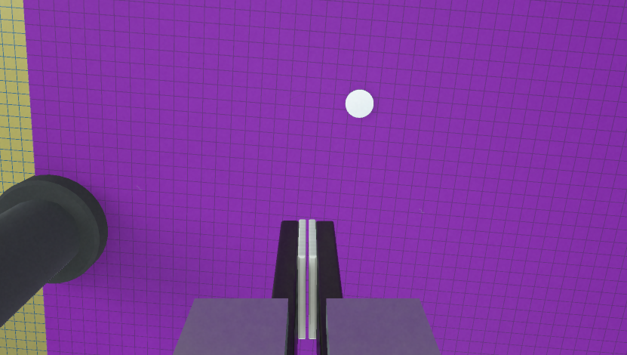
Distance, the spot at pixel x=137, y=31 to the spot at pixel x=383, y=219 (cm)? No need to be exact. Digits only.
24
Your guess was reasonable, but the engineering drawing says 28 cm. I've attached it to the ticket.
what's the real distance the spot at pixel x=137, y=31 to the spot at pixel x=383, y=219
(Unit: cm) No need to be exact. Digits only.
28
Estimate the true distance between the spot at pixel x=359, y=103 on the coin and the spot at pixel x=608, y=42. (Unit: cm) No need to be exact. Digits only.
22
